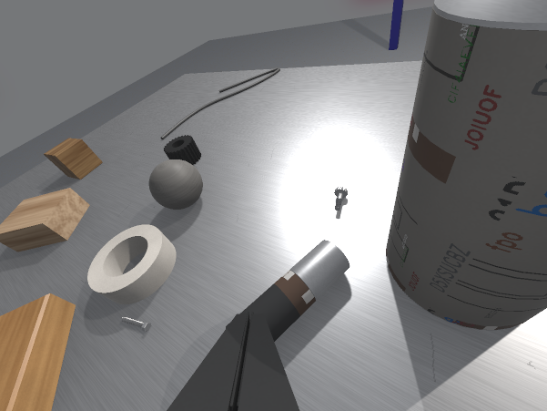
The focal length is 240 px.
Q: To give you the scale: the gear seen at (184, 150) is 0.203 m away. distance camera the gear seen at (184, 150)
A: 0.203 m
